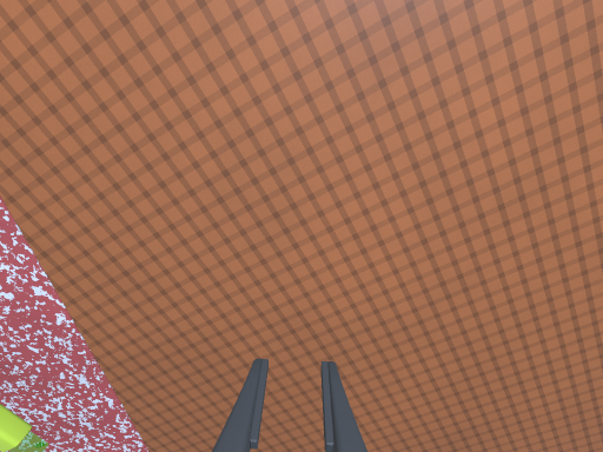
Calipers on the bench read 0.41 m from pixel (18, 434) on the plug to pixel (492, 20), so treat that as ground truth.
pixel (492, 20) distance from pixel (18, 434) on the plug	0.41 m
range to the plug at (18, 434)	0.24 m
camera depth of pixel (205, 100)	0.15 m
